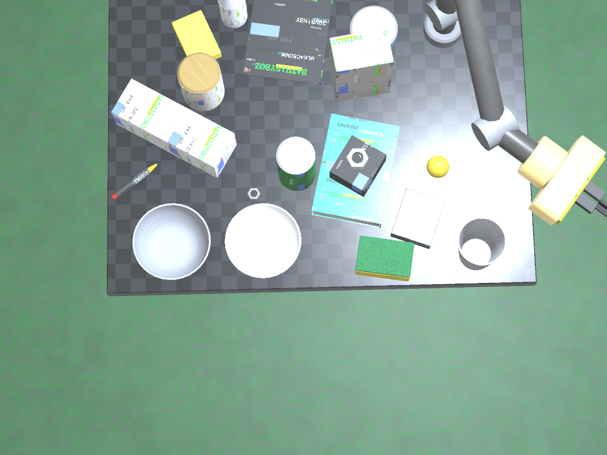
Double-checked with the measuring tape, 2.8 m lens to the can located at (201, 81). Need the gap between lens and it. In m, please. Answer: 2.8 m.
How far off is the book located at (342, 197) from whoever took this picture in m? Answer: 2.83 m.
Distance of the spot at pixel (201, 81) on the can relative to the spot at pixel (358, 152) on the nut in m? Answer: 0.33 m.
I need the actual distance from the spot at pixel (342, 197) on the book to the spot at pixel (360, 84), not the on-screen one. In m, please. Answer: 0.22 m.
